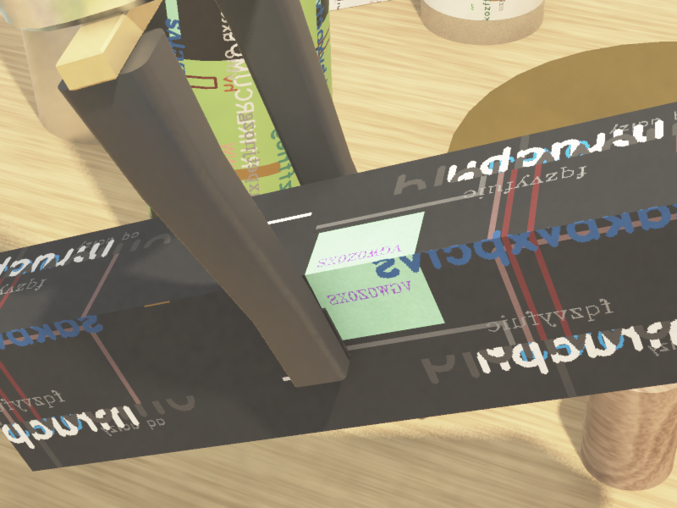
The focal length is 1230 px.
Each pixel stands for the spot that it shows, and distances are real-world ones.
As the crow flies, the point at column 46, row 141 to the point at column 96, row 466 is 222 mm.
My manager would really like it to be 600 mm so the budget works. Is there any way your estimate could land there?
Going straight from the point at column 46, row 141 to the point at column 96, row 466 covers 222 mm.
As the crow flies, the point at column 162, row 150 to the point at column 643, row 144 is 103 mm.
